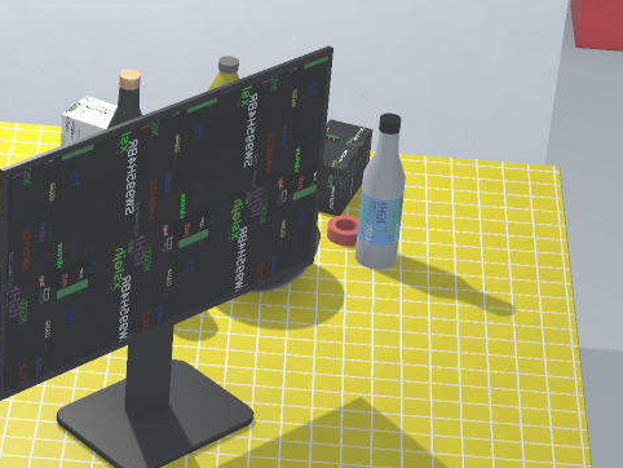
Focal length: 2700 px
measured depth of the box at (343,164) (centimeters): 394
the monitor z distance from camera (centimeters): 336
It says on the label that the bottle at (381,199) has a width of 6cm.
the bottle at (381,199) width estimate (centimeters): 6
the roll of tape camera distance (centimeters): 405
